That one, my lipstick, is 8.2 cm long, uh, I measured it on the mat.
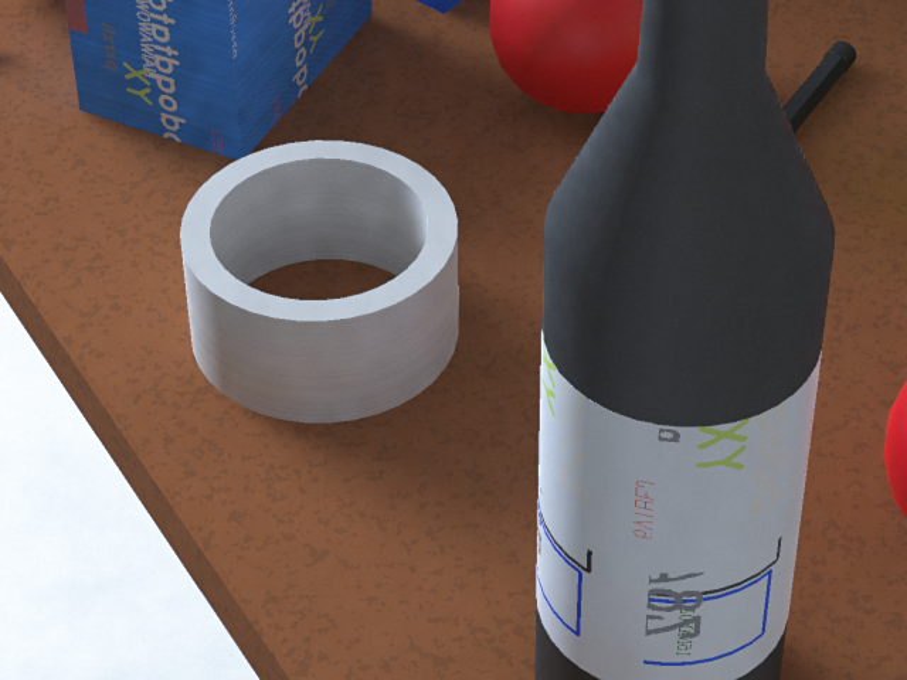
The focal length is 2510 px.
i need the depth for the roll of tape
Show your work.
Real size: about 9.3 cm
Edges: (186, 281), (457, 281)
Size in the image = 457 - 186 = 271 px
Distance from the camera = focal length * real size / size in the image = 2510 * 9.3 / 271 = 86.1 cm
